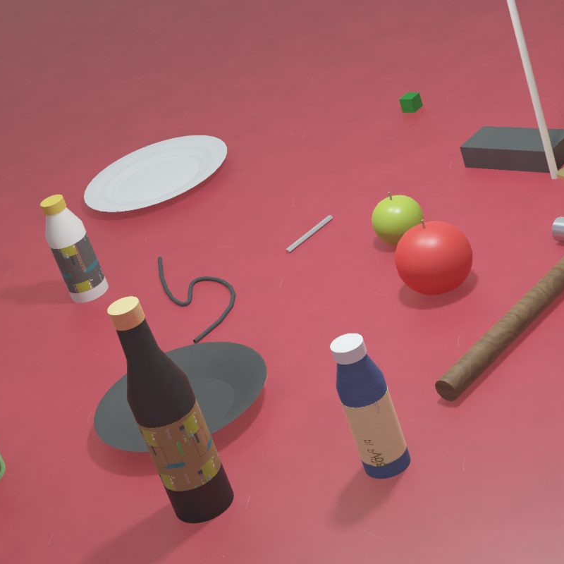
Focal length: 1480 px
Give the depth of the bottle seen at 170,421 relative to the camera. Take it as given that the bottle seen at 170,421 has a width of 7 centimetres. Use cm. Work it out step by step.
Actual size: about 7.0 cm, as given
Endpoints: (136, 421), (194, 397)
Apparent size = sqrt((194 - 136)^2 + (421 - 397)^2) = 63 px
Depth = focal length * actual size / apparent size = 1480 * 7.0 / 63 = 164.4 cm
